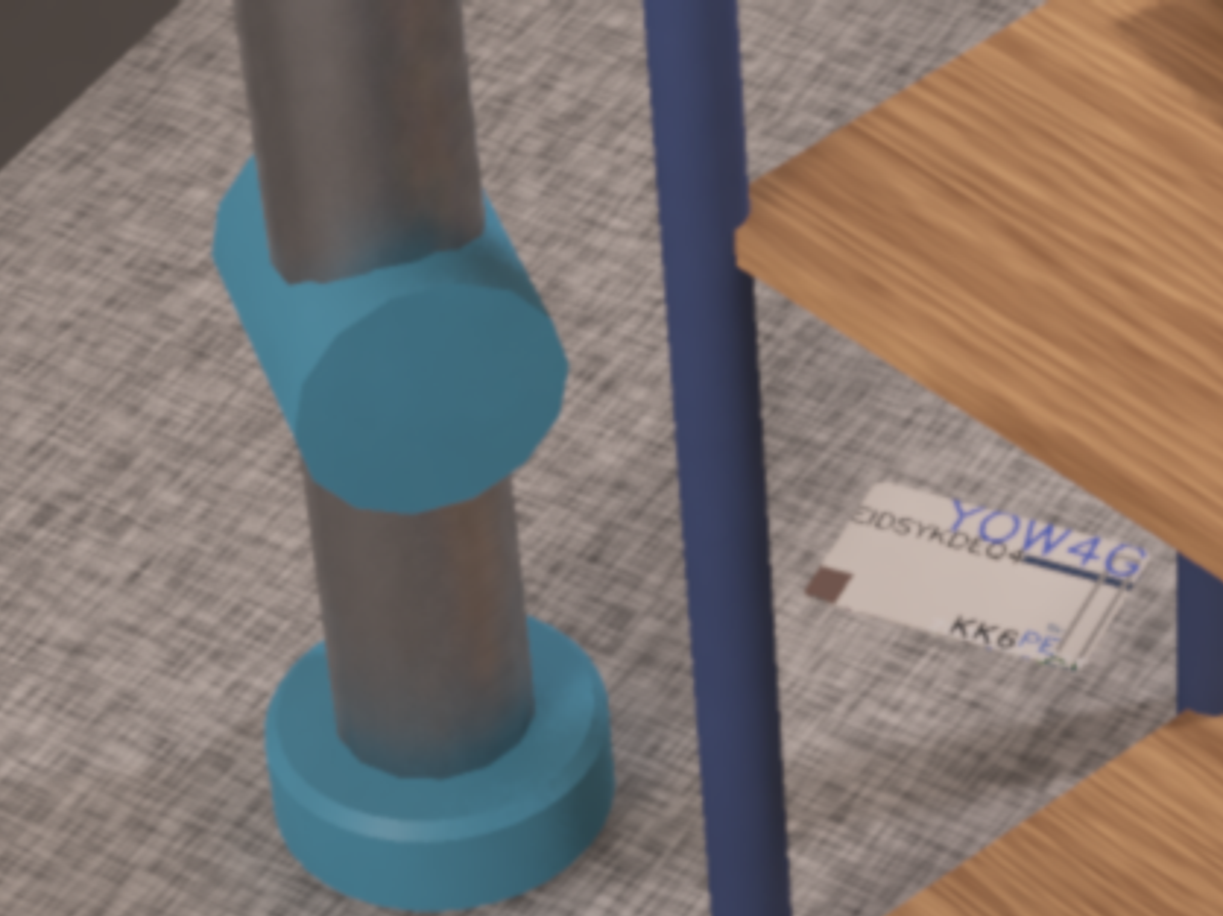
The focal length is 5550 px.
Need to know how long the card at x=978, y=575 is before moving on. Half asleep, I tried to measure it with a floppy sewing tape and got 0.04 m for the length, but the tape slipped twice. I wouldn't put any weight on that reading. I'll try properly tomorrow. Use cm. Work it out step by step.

Distance from the camera ≈ 159.9 cm
Edge pixels: (841, 537), (1115, 612)
Apparent span = sqrt((1115 - 841)^2 + (612 - 537)^2) = 284 px
Real span = distance from the camera * apparent span / focal length = 159.9 * 284 / 5550 = 8.2 cm
